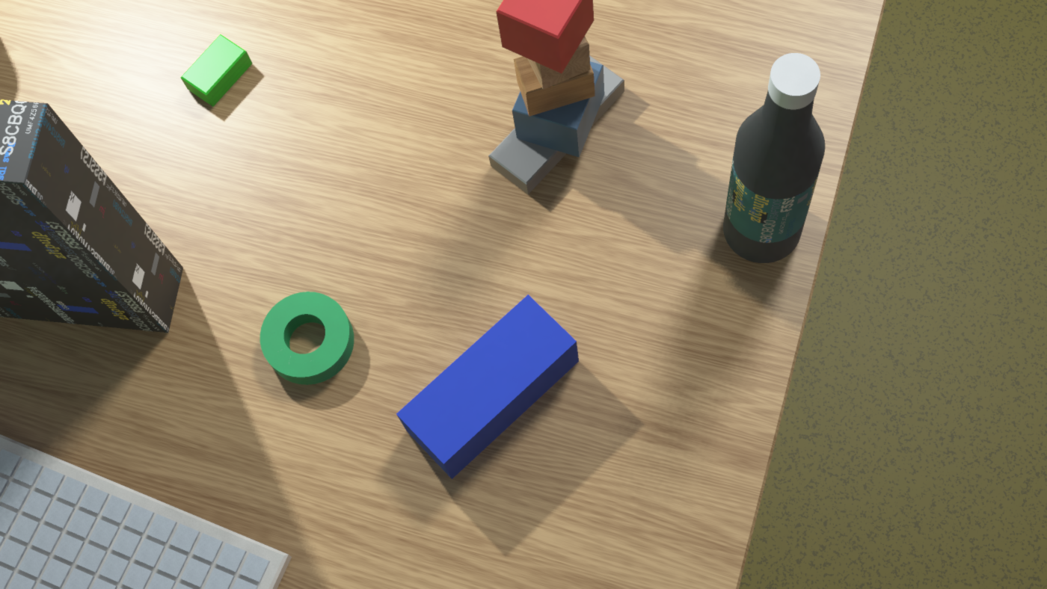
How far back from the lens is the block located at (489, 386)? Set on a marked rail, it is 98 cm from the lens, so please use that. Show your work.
Distance from the camera = 98.0 cm (given)
There's nothing to calculate: the depth is 98.0 cm.
